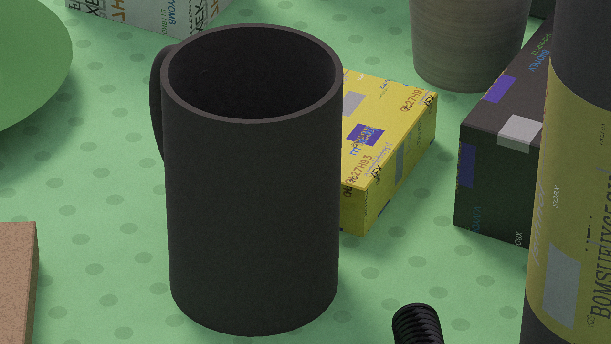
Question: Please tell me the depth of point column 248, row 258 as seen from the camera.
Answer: 0.731 meters

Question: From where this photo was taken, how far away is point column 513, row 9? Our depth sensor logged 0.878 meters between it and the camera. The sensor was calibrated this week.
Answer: 0.878 meters

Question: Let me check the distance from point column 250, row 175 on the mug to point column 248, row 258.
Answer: 0.042 meters

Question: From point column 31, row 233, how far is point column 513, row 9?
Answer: 0.265 meters

